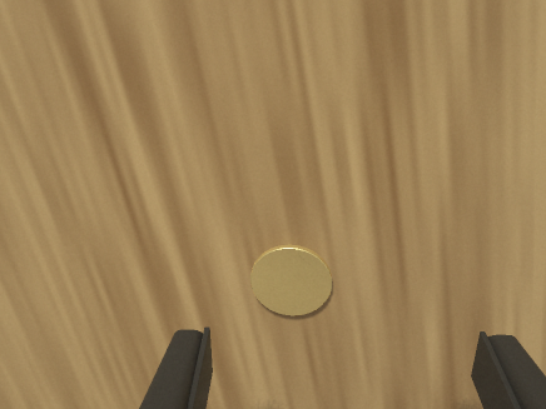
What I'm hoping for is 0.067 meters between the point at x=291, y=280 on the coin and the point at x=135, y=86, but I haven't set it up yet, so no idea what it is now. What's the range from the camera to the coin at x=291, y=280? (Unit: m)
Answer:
0.159 meters.
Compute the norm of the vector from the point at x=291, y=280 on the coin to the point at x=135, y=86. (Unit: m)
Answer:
0.069 meters.
